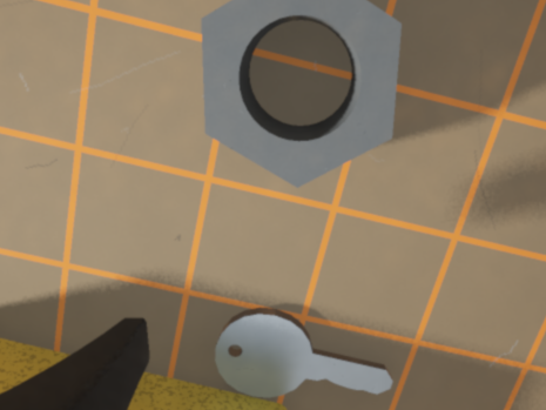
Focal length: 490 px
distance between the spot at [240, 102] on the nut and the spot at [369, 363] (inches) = 3
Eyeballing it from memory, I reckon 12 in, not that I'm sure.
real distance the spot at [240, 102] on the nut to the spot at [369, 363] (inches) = 3
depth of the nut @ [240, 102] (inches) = 4
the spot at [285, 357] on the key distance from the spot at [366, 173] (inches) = 2
